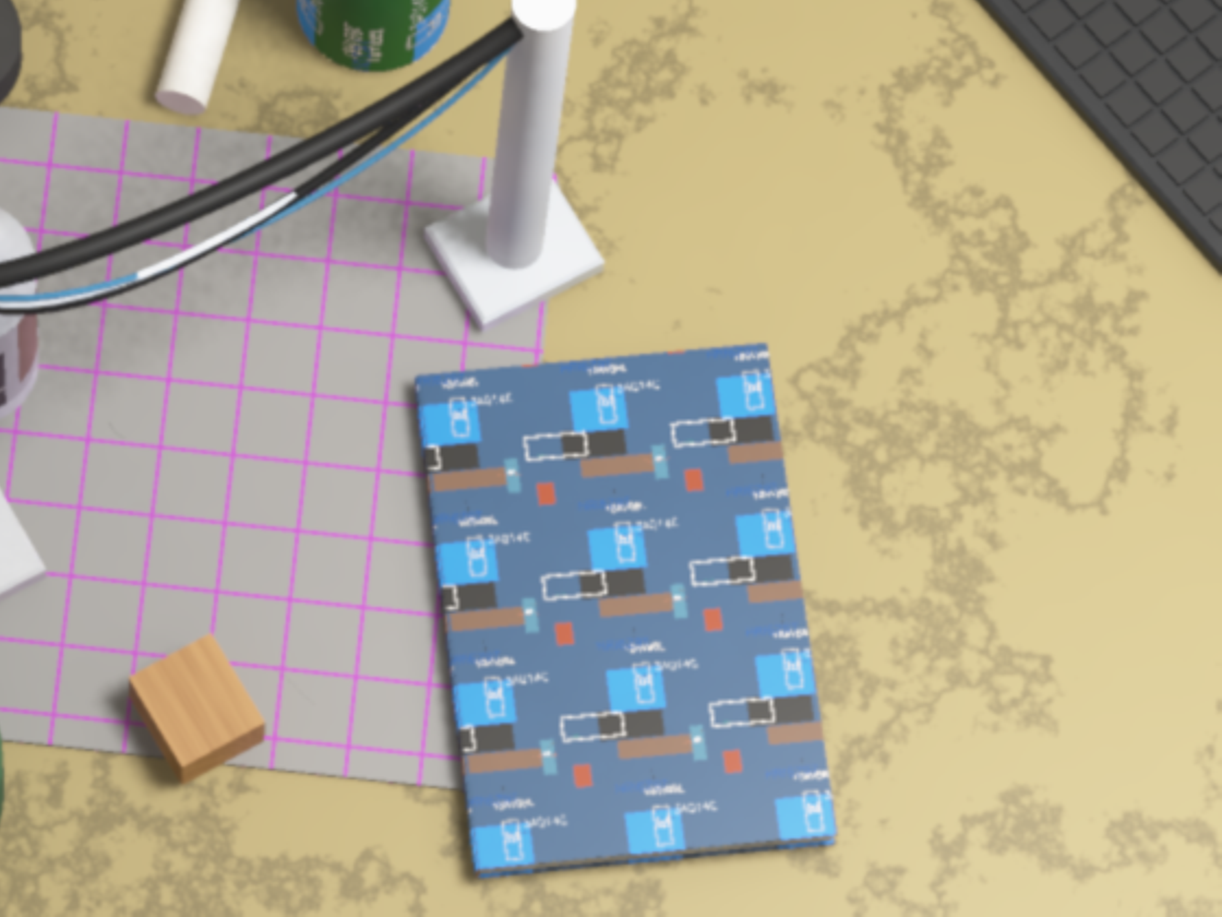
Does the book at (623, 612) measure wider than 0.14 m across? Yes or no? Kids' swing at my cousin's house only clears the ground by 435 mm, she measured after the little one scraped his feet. Yes
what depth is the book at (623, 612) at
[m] It's roughly 3.51 m from the lens.
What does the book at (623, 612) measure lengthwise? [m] Estimated 0.25 m.
